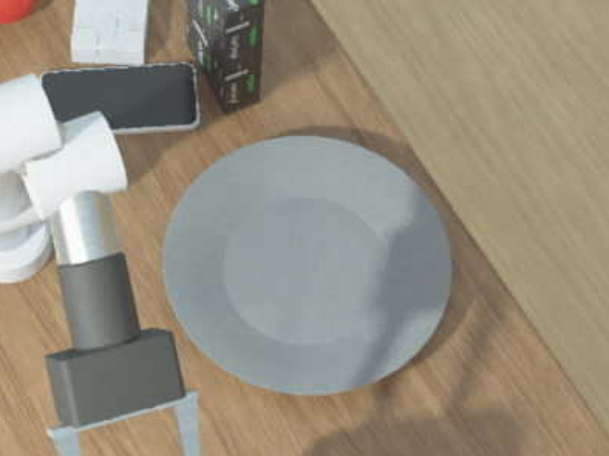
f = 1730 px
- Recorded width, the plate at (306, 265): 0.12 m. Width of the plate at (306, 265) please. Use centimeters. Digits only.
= 12
